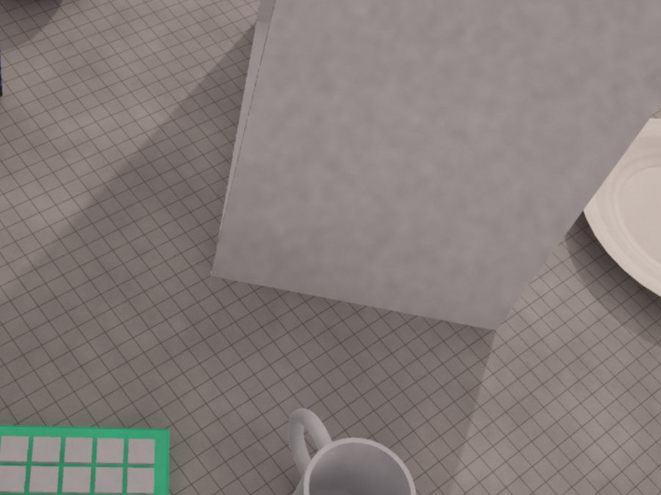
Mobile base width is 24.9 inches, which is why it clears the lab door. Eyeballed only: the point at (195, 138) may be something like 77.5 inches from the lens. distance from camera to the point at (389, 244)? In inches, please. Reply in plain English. Roughly 26.7 inches from the viewpoint.
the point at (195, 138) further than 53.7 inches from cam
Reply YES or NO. NO
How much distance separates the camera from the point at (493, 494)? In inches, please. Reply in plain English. Roughly 26.7 inches.
